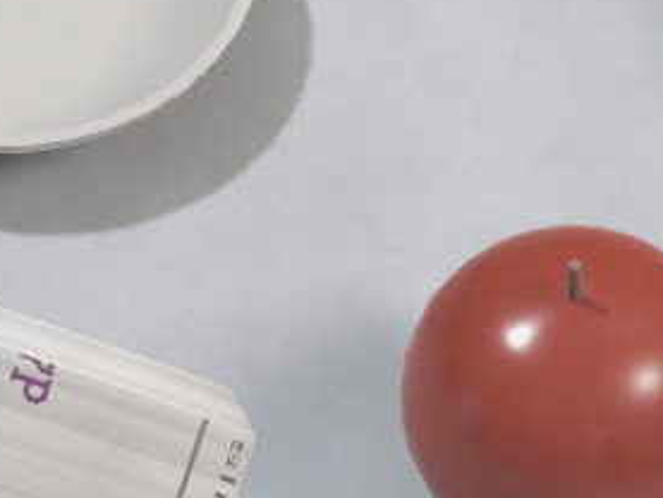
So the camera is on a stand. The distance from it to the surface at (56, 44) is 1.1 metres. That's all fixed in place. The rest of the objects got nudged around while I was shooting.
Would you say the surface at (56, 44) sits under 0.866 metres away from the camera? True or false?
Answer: false
